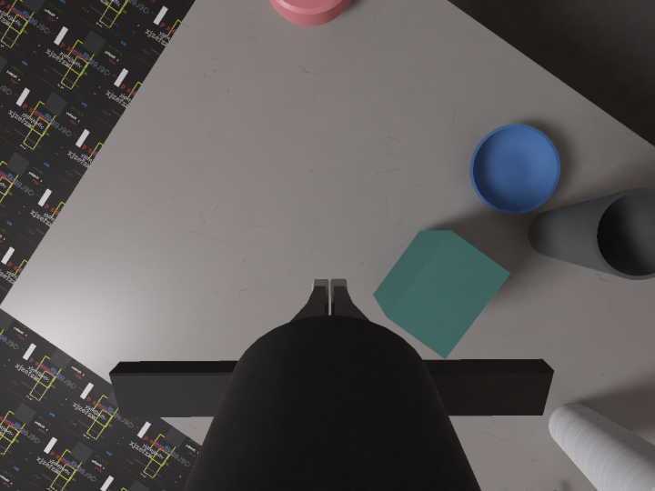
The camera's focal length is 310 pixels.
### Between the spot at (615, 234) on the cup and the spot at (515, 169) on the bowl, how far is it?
0.098 m

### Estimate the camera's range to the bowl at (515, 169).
0.308 m

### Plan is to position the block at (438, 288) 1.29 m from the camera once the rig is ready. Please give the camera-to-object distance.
0.234 m

